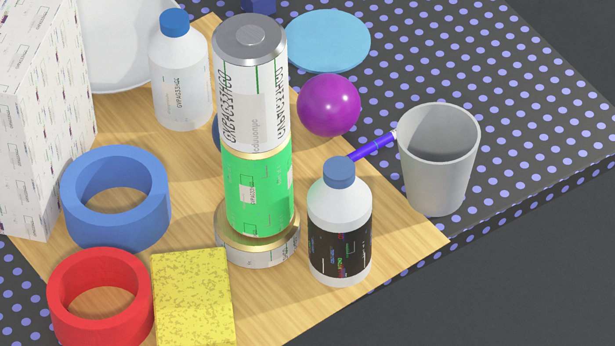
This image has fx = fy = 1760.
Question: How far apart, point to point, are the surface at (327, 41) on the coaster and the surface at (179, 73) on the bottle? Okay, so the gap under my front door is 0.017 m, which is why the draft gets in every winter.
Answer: About 0.21 m

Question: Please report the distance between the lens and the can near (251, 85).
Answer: About 1.54 m

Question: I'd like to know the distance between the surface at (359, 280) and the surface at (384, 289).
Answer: About 0.75 m

